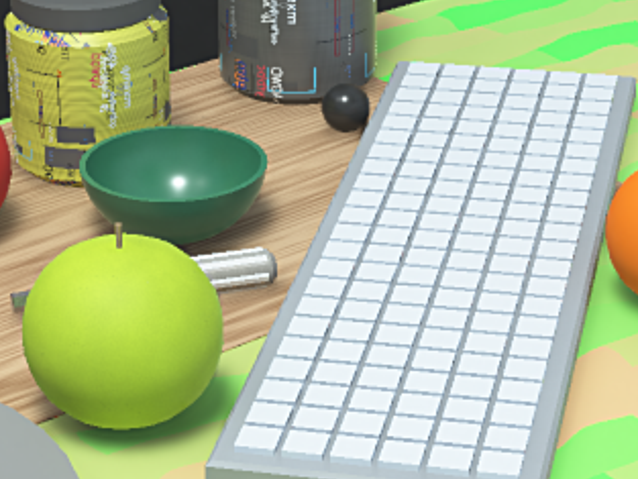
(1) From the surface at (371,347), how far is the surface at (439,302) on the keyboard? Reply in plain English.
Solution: My estimate is 5.1 cm.
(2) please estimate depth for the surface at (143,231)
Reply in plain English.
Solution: Roughly 110.5 cm.
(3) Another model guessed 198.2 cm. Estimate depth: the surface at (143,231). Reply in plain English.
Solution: It's about 110.5 cm away.
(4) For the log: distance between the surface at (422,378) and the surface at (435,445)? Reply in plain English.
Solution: About 5.4 cm.
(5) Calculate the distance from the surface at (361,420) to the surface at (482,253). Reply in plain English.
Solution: Looks like 16.3 cm.
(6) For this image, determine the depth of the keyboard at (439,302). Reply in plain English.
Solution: 103.5 cm, roughly.
